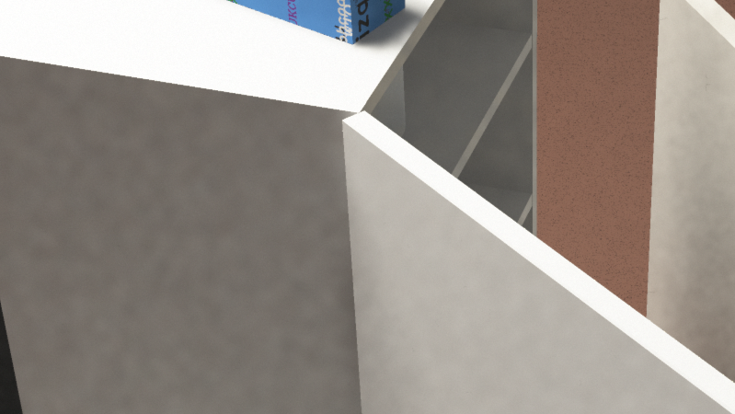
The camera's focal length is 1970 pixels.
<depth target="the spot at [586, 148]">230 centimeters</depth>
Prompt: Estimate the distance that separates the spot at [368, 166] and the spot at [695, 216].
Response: 50.9 centimeters

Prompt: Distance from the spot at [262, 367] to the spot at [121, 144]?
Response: 12 centimeters

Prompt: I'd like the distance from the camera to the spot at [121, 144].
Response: 81.9 centimeters

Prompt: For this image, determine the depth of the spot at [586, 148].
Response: 230 centimeters

